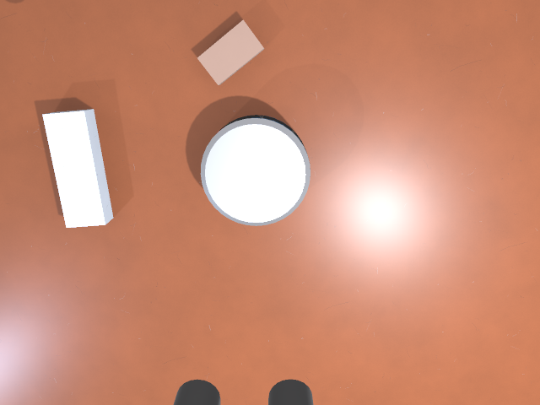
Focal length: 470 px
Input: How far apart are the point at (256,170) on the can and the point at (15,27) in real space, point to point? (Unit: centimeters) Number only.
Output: 21.9
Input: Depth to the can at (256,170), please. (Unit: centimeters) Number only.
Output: 35.5
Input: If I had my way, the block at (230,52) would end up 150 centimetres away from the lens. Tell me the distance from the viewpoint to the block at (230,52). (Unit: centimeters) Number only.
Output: 35.3
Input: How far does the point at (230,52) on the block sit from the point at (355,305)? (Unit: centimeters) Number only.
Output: 24.3
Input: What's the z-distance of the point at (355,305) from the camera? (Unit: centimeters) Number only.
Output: 42.3
